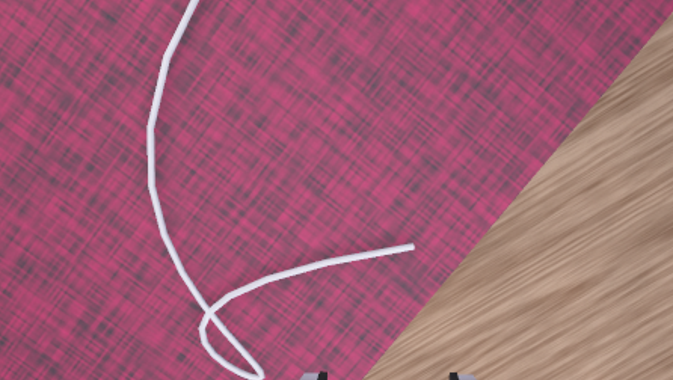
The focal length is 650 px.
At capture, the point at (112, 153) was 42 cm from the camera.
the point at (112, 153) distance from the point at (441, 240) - 21 cm.
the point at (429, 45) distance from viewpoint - 40 cm.
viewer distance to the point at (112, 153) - 42 cm.
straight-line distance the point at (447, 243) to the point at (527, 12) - 15 cm.
